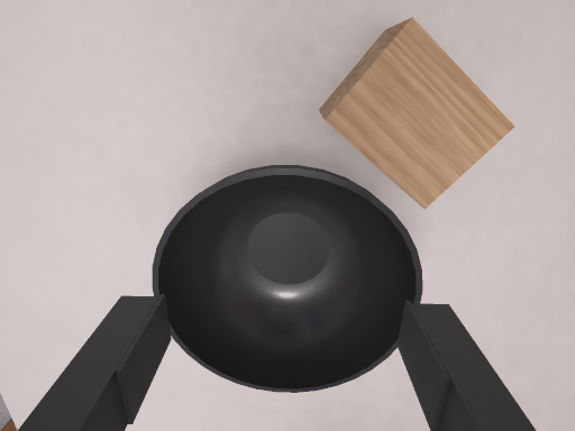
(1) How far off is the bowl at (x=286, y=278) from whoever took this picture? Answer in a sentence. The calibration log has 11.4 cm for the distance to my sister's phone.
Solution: Measured from the camera, the bowl at (x=286, y=278) is 21.3 cm away.
